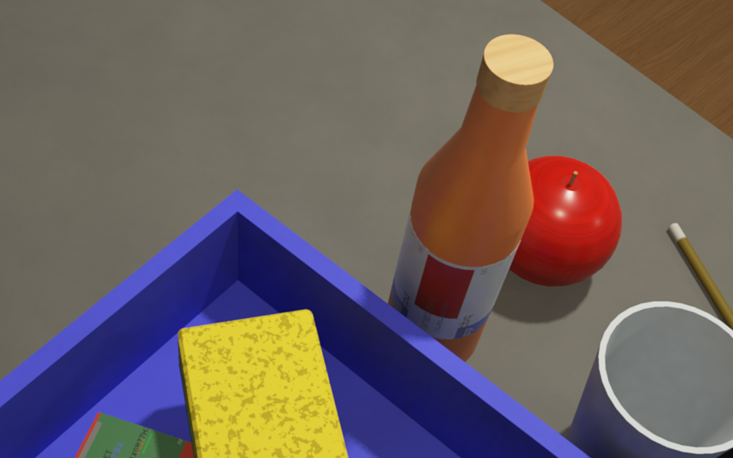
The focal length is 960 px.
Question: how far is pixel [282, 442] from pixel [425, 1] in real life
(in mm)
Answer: About 431 mm, straight-line.

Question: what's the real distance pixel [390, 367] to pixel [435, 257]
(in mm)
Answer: Roughly 80 mm in a straight line.

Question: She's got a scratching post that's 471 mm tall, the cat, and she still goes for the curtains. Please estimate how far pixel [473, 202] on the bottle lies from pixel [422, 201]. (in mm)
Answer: 31 mm

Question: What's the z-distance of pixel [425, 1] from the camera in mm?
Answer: It's 771 mm away.

